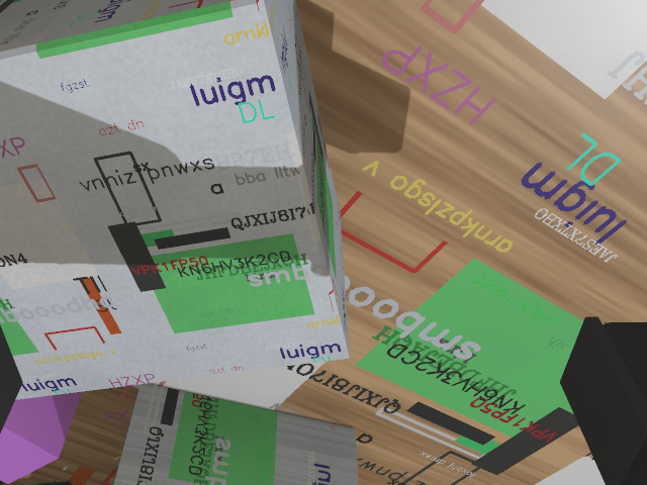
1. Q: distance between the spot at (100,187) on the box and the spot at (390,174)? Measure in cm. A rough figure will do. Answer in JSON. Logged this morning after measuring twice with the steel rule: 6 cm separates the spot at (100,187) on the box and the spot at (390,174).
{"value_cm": 6}
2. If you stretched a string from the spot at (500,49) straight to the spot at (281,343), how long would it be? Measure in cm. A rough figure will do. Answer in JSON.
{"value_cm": 6}
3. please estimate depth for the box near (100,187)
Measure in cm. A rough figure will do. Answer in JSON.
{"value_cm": 7}
